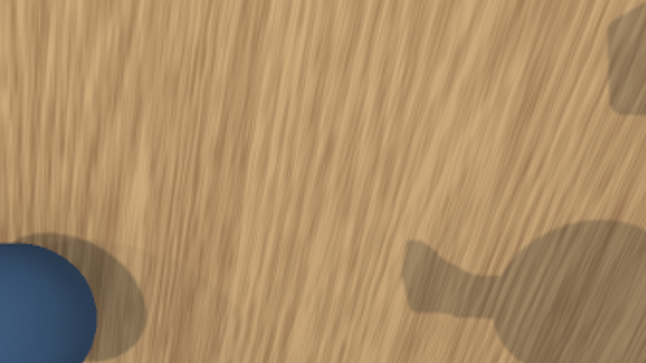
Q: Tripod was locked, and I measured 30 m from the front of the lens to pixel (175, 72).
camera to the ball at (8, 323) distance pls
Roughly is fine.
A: 28 cm.
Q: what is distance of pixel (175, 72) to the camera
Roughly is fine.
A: Roughly 30 cm. The 30 m figure must have the wrong number or unit.
